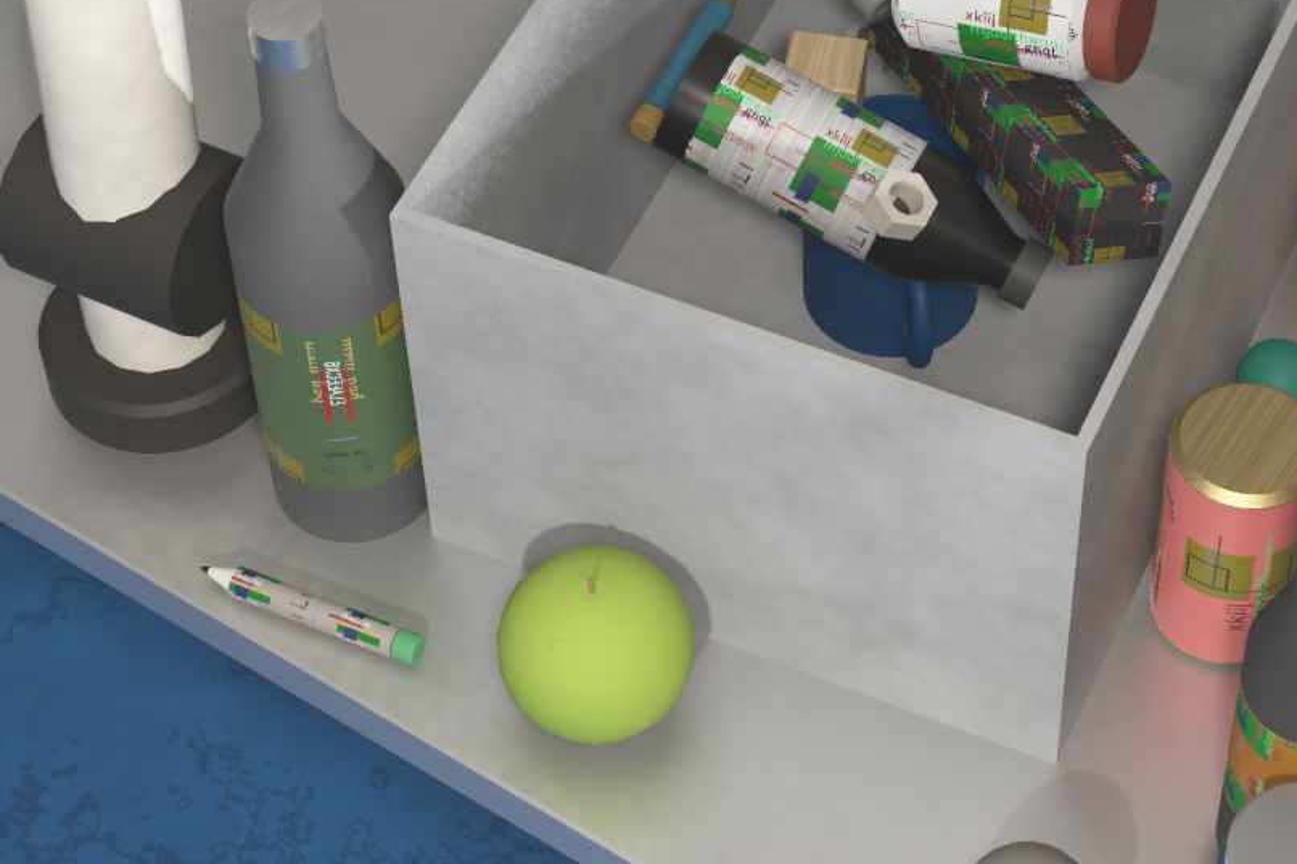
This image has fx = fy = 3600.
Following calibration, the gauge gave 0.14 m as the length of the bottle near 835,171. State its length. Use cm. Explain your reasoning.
Physical size ≈ 14.0 cm (your figure)
So the length is 14.0 cm.
